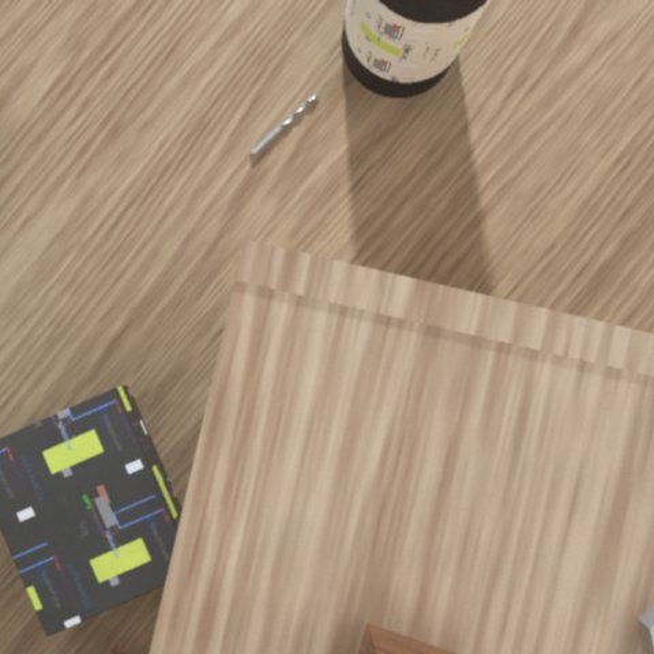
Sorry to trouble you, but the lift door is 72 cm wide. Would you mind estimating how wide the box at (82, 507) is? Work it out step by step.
Depth: about 60.3 cm
Edges: (8, 544), (166, 475)
Apparent span = sqrt((166 - 8)^2 + (544 - 475)^2) = 172 px
Focal length: about 980 px
Actual span = depth * apparent span / focal length = 60.3 * 172 / 980 = 10.6 cm
